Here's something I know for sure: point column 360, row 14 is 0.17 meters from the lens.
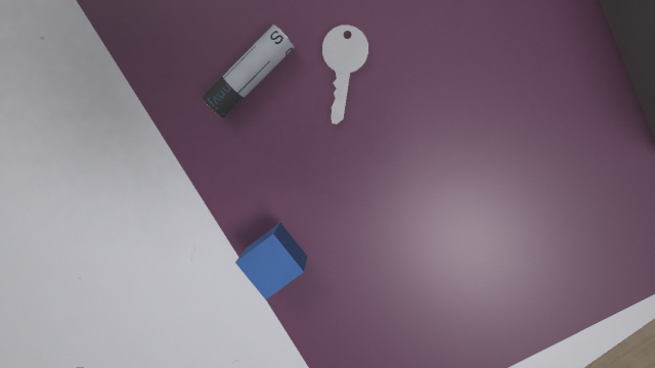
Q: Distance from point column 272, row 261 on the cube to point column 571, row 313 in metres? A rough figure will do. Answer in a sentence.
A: In the real scene, point column 272, row 261 on the cube and point column 571, row 313 are separated by 0.14 meters, point to point.
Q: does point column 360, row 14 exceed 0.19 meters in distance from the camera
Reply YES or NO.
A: NO.
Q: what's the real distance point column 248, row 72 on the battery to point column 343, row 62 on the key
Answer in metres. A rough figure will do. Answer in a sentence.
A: Going straight from point column 248, row 72 on the battery to point column 343, row 62 on the key covers 0.04 meters.
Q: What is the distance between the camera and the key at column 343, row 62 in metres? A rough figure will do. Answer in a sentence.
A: The distance between the lens and the key at column 343, row 62 is 0.17 meters.
